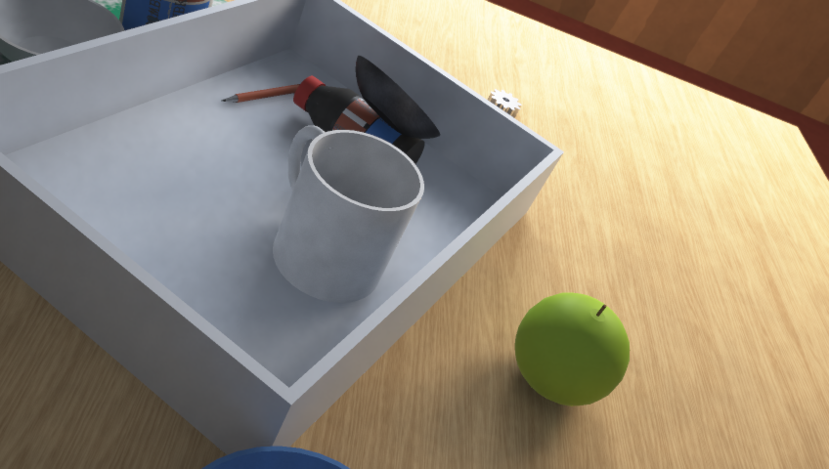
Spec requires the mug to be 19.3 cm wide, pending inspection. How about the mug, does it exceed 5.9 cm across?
Yes
